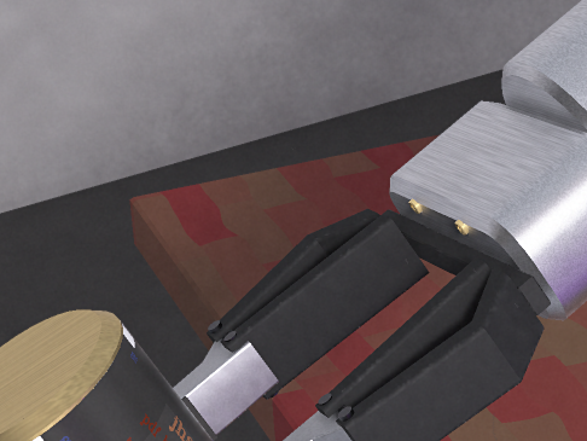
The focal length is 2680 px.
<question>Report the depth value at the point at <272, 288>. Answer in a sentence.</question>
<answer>The camera is separated from the point at <272, 288> by 84.8 cm.</answer>
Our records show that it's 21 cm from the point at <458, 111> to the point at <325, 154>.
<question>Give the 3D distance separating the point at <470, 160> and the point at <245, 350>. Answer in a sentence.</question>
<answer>Going straight from the point at <470, 160> to the point at <245, 350> covers 8.9 cm.</answer>
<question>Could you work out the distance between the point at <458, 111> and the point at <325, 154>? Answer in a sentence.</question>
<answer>As the crow flies, the point at <458, 111> to the point at <325, 154> is 21 cm.</answer>
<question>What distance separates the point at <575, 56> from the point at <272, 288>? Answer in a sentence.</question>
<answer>A string stretched from the point at <575, 56> to the point at <272, 288> would measure 12.4 cm.</answer>
